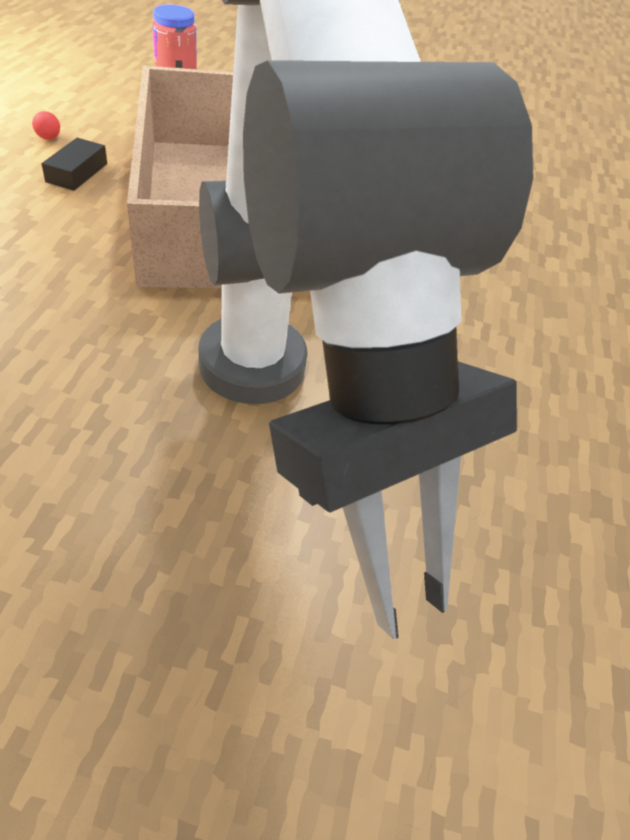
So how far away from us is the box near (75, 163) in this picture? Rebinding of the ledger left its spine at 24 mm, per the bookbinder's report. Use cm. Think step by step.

True size ≈ 6.1 cm
Edge pixels: (63, 147), (87, 179)
Apparent size = √((87 - 63)² + (179 - 147)²) = 40 px
Focal length ≈ 650 px
Depth = focal length × true size / apparent size = 650 × 6.1 / 40 = 99.1 cm
